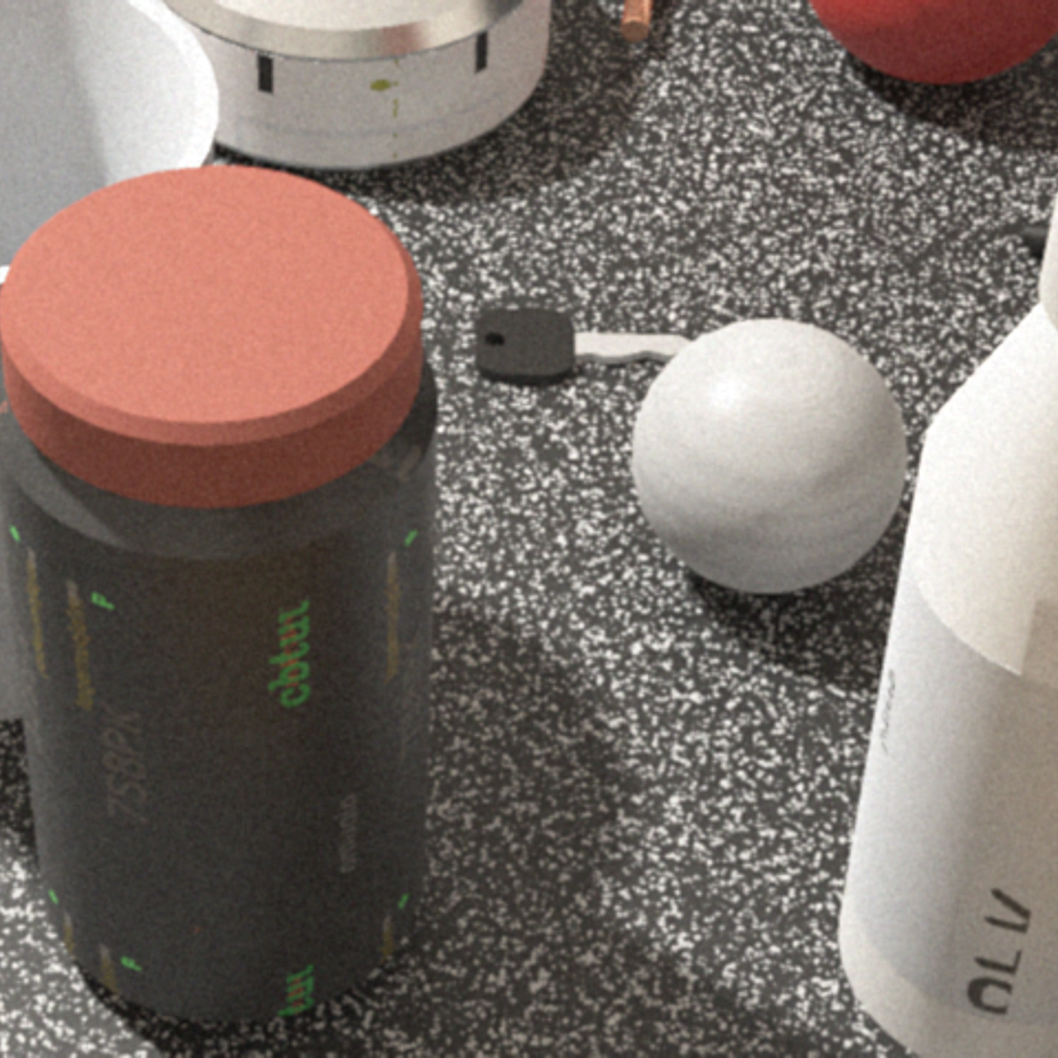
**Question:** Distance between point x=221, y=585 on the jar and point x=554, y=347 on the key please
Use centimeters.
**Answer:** 19.3 cm.

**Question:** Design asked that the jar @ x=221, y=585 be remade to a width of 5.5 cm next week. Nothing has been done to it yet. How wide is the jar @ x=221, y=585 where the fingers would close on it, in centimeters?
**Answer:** 5.9 cm.

